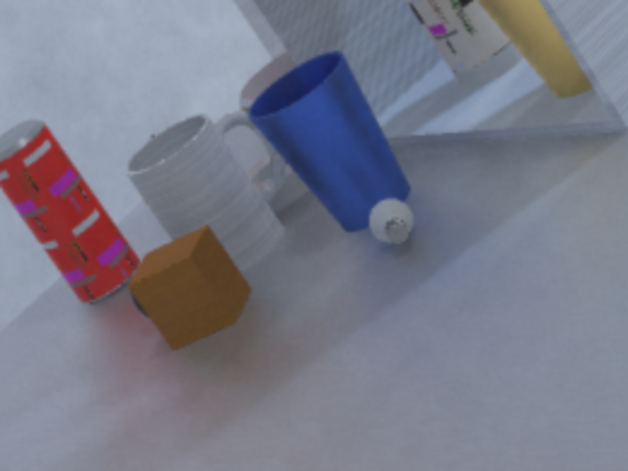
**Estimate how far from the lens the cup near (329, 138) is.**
around 2.15 m

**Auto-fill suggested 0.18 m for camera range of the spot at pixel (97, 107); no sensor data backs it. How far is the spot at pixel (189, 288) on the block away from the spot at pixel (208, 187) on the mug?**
around 0.09 m

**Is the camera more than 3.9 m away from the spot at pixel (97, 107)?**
no

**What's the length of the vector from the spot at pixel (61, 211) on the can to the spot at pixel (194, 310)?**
around 0.21 m

